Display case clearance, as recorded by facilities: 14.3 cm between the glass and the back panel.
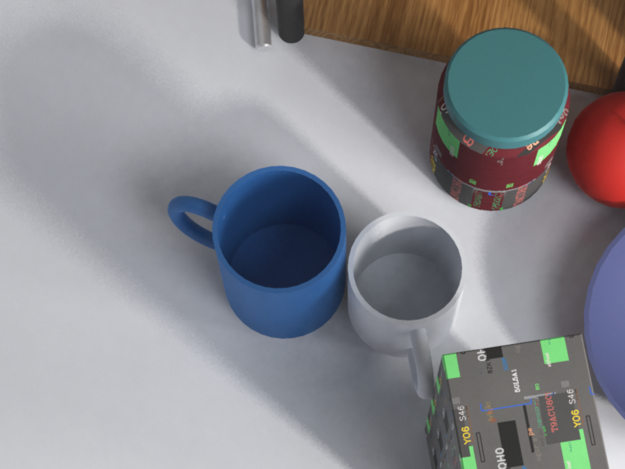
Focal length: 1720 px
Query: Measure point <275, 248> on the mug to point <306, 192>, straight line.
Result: 7.8 cm.
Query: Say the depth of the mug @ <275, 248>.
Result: 111 cm.
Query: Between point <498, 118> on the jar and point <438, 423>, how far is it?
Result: 18.1 cm.
